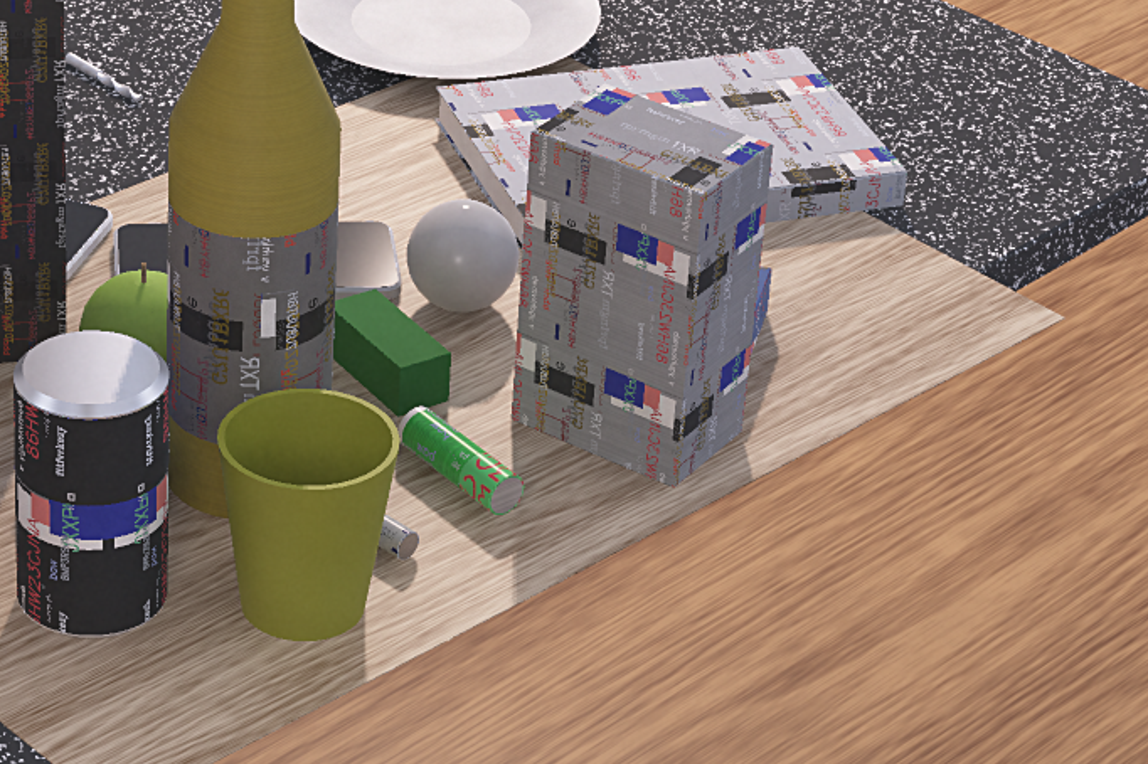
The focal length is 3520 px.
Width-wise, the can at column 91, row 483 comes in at 0.06 metres.
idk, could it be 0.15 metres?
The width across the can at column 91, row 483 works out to 0.06 metres.
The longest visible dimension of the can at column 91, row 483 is 0.13 metres.
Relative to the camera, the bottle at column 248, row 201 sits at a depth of 1.53 metres.
